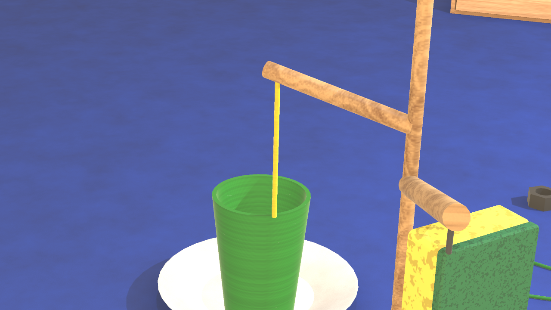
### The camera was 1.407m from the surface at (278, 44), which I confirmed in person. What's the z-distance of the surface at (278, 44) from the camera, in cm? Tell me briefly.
The camera is 140.7 cm from the surface at (278, 44).

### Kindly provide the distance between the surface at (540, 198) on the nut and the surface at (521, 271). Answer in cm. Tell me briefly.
I get 51.7 cm.

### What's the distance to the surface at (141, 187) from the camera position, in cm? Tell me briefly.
The depth is 91.2 cm.

